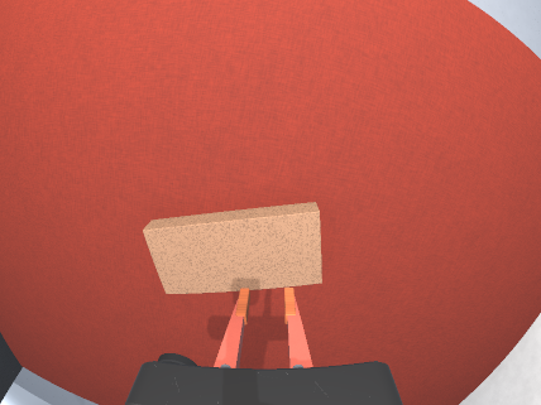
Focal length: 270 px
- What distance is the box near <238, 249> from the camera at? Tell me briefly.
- Depth: 0.326 m.
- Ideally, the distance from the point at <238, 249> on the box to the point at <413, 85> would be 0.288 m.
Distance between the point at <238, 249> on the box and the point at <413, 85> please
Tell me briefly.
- I get 0.302 m.
